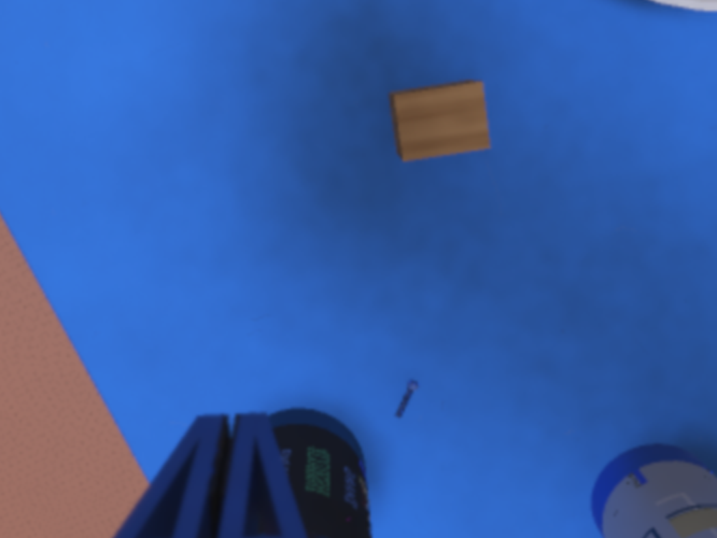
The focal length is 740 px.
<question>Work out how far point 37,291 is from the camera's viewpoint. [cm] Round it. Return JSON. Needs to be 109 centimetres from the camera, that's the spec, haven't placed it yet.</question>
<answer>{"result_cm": 98}</answer>
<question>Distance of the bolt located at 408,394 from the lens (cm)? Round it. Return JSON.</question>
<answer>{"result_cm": 34}</answer>
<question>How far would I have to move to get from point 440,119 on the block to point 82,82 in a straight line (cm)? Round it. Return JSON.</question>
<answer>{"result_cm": 15}</answer>
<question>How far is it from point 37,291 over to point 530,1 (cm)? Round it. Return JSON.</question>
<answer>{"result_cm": 86}</answer>
